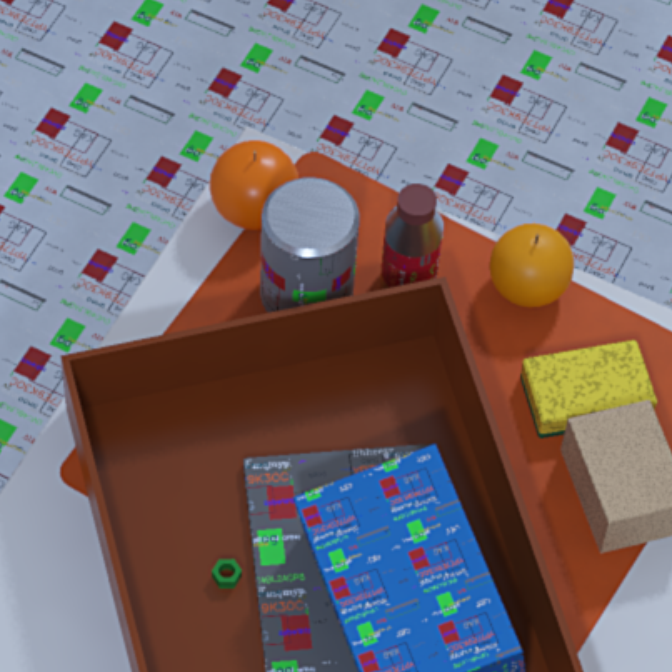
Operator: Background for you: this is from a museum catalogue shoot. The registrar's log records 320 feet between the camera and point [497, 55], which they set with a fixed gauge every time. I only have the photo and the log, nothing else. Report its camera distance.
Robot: Roughly 10.7 feet. The 320 feet figure must have the wrong number or unit.
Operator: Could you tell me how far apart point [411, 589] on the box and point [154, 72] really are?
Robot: 5.3 feet
